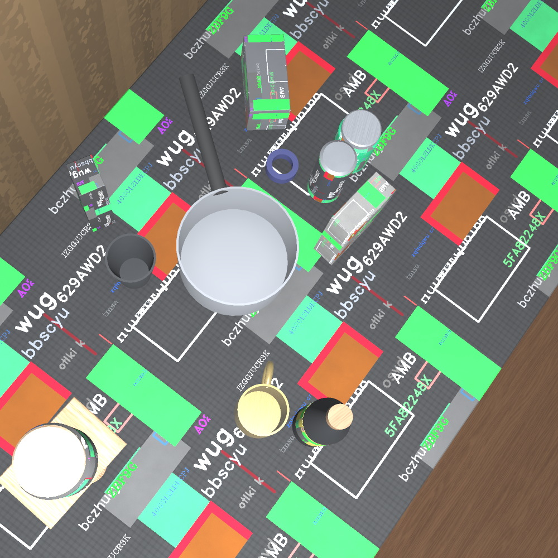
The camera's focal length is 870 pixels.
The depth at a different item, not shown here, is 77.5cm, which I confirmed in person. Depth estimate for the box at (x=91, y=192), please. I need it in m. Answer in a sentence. It's about 1.122 m away.
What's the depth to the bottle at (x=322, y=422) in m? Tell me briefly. Somewhere near 1.074 m.
